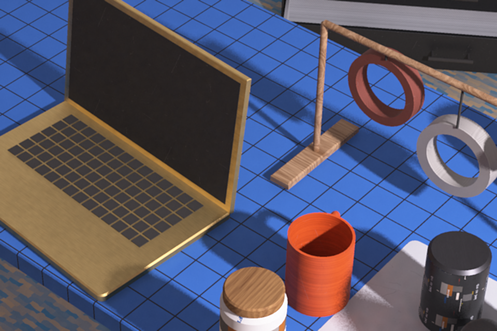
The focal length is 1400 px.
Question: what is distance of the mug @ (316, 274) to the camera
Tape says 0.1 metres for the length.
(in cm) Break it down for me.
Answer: Real size ≈ 10.0 cm (from the question)
Edges: (316, 316), (322, 212)
Size in the image = √((322 − 316)² + (316 − 212)²) = 104 px
Distance from the camera = focal length × real size / size in the image = 1400 × 10.0 / 104 = 134.6 cm
